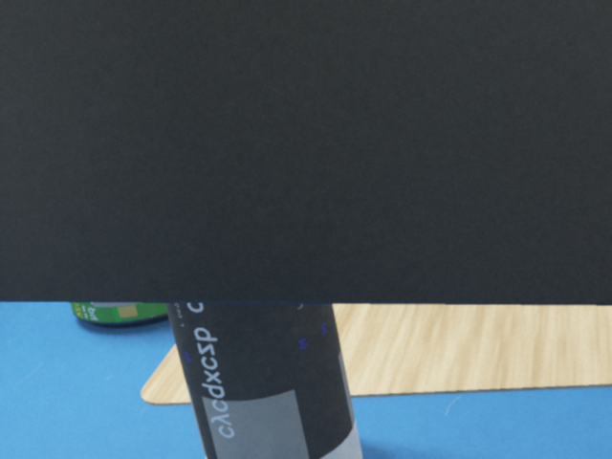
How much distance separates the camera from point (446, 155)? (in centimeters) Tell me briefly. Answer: Measured from the camera, point (446, 155) is 16.6 cm away.
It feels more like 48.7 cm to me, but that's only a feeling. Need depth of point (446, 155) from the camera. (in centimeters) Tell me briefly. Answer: Point (446, 155) is at a depth of 16.6 cm.
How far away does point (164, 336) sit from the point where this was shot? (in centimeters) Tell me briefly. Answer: Point (164, 336) has a depth from the camera of 43 cm.
